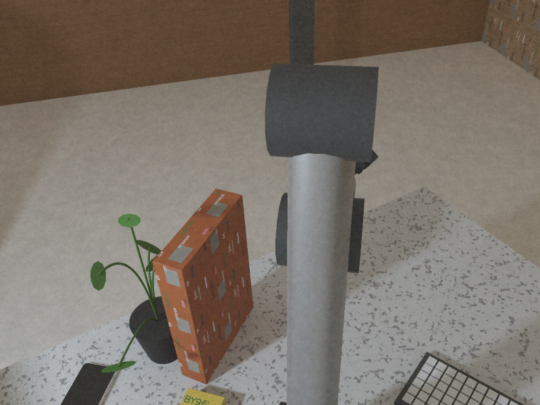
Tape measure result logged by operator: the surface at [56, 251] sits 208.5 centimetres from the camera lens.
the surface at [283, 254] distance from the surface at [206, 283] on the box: 26.3 centimetres
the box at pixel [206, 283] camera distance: 77.4 centimetres
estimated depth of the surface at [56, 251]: 208.5 centimetres
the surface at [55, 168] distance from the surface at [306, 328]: 233.8 centimetres
